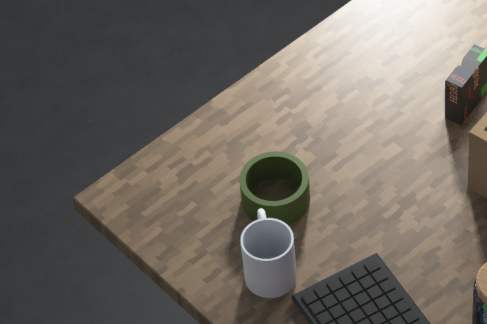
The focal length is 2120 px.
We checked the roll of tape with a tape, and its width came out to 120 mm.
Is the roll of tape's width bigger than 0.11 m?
Yes
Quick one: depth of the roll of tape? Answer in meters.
3.79
